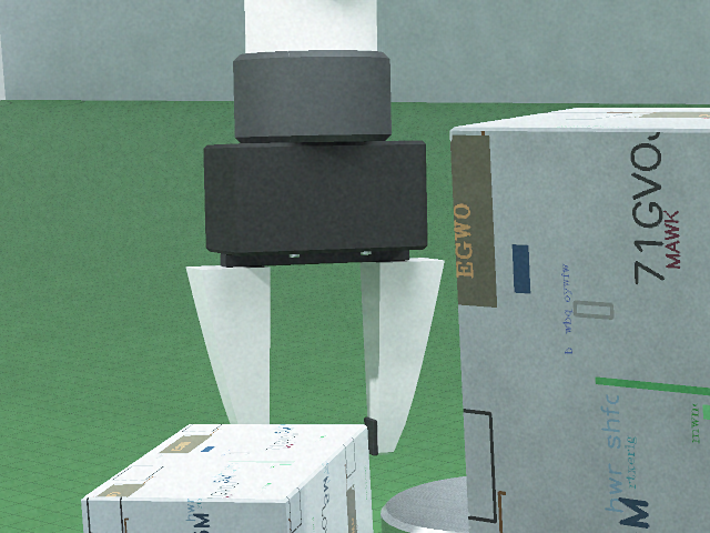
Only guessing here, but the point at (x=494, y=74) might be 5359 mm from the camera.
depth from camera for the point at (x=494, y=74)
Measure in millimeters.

4560 mm

